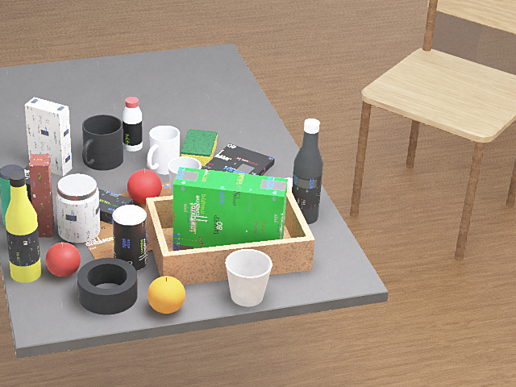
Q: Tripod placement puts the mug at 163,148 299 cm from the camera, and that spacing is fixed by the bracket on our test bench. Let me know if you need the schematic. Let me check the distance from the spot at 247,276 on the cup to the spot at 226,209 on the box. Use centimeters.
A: It comes to 17 cm.
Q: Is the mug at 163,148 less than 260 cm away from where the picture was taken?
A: No
